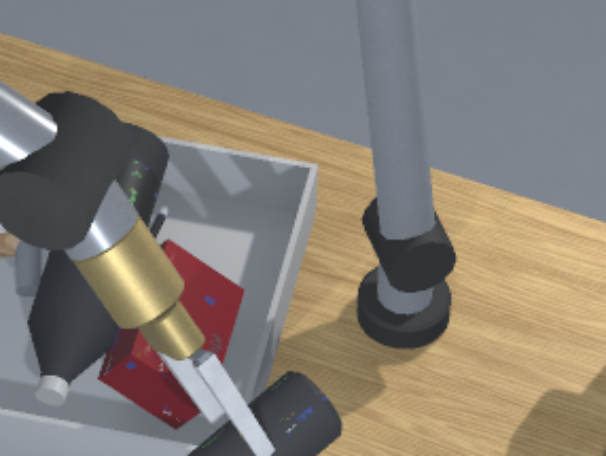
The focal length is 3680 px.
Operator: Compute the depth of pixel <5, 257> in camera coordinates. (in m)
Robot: about 3.83m
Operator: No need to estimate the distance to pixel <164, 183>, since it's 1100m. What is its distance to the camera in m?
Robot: 1100m can't be right. It looks like about 3.9m.
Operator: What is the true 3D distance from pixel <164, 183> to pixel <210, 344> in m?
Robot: about 0.27m
